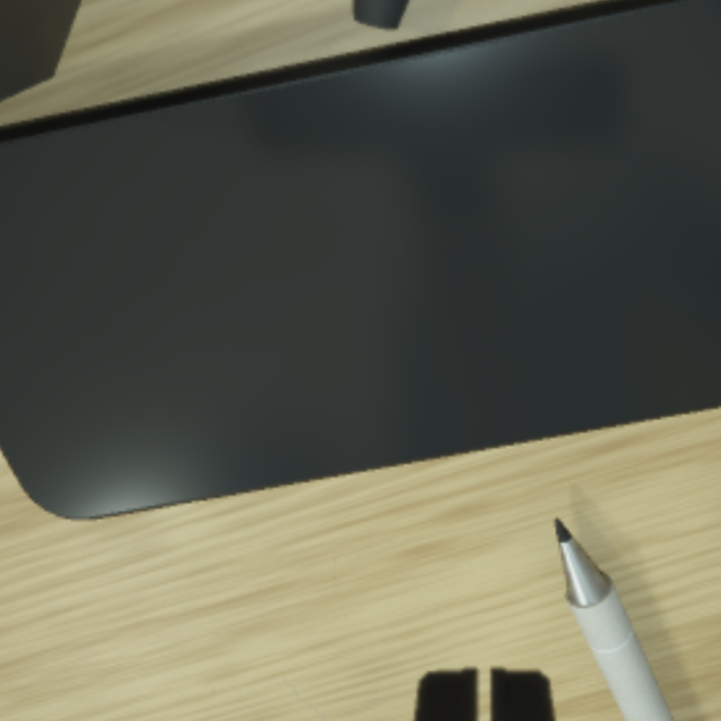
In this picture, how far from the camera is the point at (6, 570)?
19.4 cm
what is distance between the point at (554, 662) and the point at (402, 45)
13.8 cm
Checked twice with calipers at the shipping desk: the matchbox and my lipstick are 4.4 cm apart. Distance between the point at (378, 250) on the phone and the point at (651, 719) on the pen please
12.6 cm
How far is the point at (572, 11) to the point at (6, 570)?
15.6 cm
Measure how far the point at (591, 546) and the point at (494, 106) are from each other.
9.5 cm
